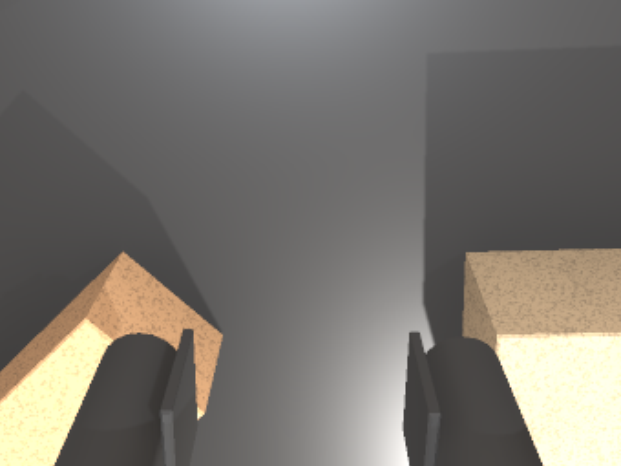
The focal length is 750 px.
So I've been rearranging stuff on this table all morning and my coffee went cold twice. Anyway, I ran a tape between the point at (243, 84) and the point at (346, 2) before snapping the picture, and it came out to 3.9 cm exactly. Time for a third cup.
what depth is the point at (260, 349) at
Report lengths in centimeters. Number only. 26.3
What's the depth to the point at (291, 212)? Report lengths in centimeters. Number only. 24
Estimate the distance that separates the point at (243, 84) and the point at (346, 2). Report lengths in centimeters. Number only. 3.9
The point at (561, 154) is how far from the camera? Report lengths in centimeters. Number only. 23
